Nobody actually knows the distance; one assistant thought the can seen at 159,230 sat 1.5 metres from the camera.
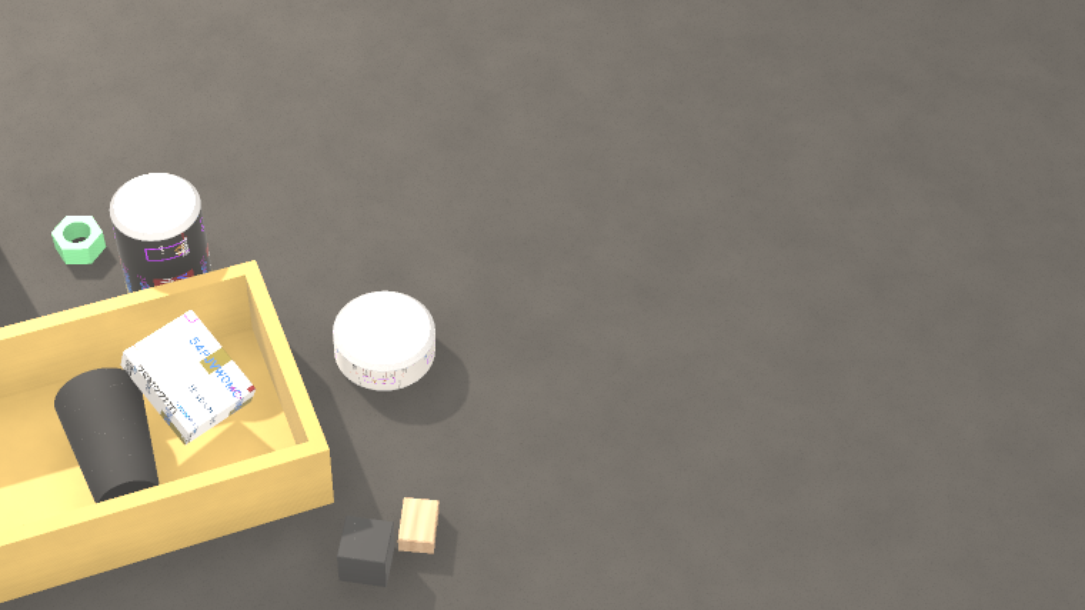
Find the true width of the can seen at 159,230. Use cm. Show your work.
Distance ≈ 139.2 cm
Edges: (116, 238), (203, 218)
Span in the image = √((203 − 116)² + (238 − 218)²) = 89 px
Focal length ≈ 1720 px
Physical span = distance × span in the image ÷ focal length = 139.2 × 89 ÷ 1720 = 7.2 cm
